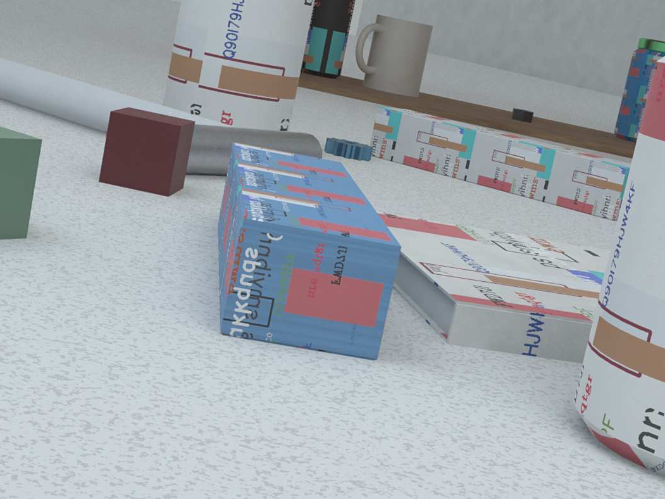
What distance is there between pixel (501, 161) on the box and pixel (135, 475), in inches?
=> 26.1 in
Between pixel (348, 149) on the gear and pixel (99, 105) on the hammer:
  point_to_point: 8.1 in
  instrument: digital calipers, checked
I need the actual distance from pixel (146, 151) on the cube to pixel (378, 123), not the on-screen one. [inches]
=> 14.8 in
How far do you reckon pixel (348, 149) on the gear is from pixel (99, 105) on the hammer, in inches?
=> 8.1 in
